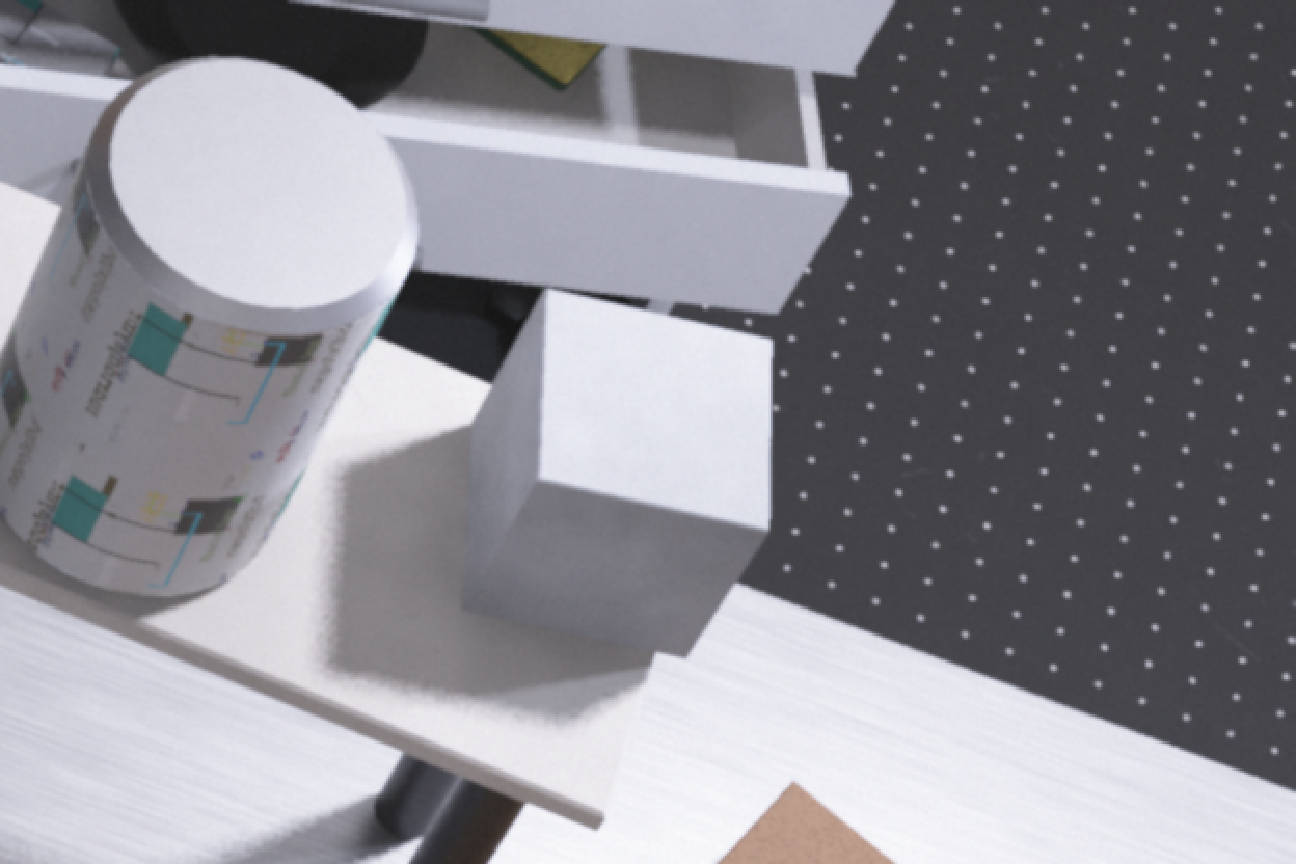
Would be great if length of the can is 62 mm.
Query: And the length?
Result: ~125 mm
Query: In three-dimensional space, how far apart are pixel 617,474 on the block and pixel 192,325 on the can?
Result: ~123 mm
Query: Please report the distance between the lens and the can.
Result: ~1150 mm
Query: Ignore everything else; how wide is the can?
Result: ~72 mm
